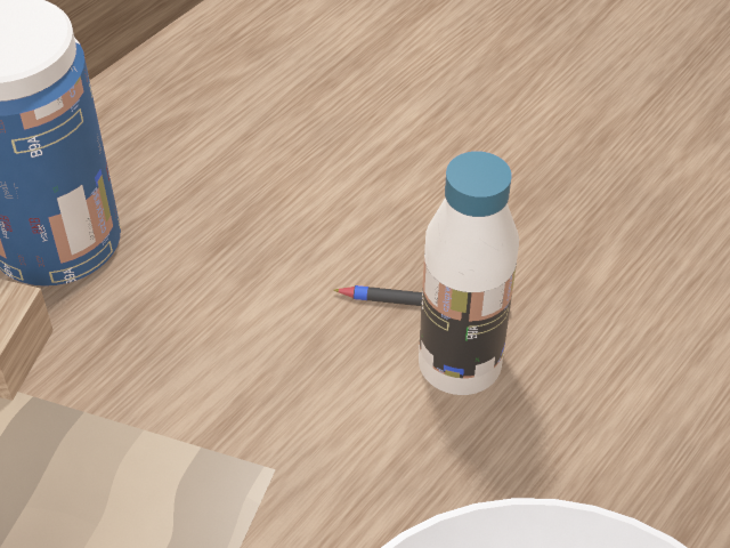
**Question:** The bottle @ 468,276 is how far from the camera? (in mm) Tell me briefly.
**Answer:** 588 mm or so.

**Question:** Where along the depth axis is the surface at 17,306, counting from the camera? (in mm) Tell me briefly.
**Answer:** The depth is 652 mm.

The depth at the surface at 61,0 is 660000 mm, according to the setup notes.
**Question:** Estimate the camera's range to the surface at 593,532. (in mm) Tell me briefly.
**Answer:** Close to 536 mm.

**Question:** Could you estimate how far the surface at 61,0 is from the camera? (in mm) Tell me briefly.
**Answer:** I think there's been a mix-up: it looks like 2373 mm, not 660000 mm.

